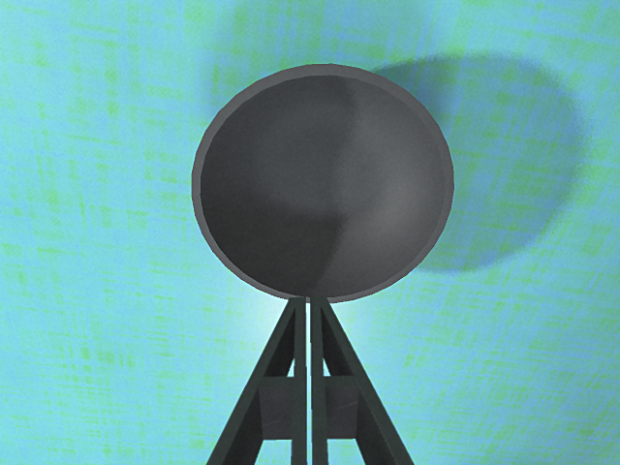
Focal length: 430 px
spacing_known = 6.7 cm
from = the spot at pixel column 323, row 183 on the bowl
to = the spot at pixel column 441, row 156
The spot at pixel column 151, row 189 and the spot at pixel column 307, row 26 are 11.9 cm apart.
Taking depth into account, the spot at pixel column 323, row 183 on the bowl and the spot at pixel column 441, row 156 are 6.7 cm apart.
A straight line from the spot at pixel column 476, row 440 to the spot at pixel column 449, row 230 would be 20.5 cm long.
